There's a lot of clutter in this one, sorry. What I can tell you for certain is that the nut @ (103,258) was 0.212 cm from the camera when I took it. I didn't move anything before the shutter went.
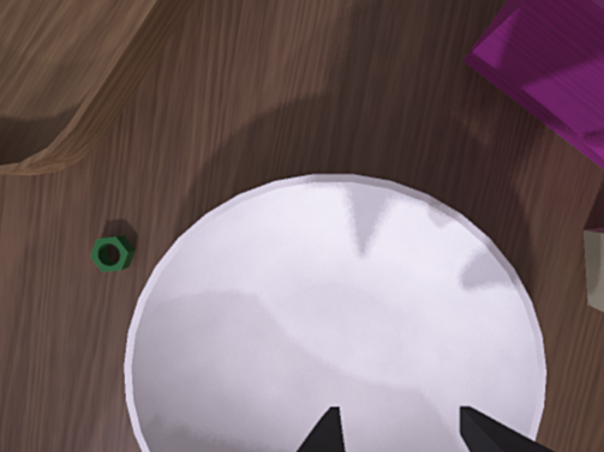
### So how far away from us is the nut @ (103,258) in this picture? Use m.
It looks closer to 0.212 m, so I'd double-check that 0.212 cm.

